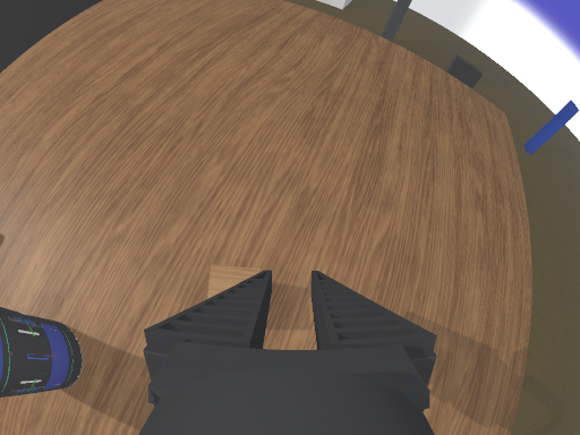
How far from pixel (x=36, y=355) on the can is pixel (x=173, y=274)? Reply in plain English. The distance is about 14.4 cm.
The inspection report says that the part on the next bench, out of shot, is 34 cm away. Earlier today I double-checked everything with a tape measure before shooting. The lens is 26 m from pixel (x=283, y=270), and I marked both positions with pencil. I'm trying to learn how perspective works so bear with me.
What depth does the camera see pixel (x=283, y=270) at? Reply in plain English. Roughly 26 cm. The 26 m figure must have the wrong number or unit.
